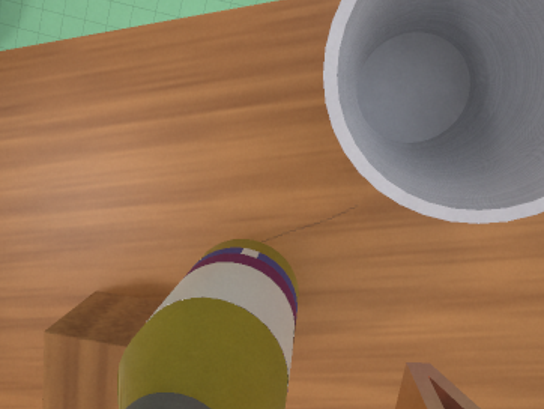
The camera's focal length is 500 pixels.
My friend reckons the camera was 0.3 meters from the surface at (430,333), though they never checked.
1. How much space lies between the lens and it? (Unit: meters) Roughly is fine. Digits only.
0.22
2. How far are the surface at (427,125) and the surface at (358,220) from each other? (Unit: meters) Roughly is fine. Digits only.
0.05
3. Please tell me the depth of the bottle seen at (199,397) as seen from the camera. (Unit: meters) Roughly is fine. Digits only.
0.11
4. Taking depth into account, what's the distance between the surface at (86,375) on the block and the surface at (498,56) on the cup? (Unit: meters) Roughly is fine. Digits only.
0.18
